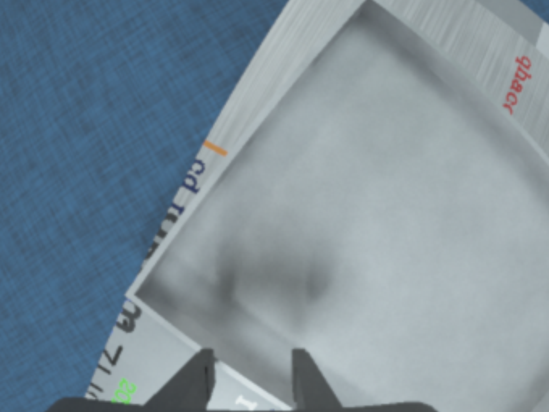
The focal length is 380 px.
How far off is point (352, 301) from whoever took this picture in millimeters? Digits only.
188
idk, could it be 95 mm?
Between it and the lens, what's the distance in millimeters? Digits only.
188
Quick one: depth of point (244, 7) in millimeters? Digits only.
184
